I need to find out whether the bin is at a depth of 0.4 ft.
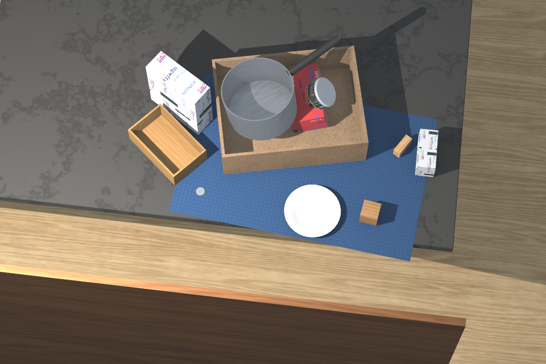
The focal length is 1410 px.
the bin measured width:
0.4 ft
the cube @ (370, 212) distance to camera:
12.6 ft
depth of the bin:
13 ft
